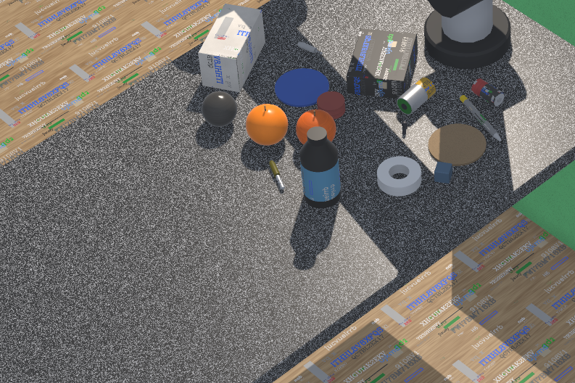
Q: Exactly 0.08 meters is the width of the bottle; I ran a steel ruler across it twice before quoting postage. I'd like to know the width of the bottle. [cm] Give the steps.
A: Actual span ≈ 8.0 cm (from the question)
Answer: 8.0 cm
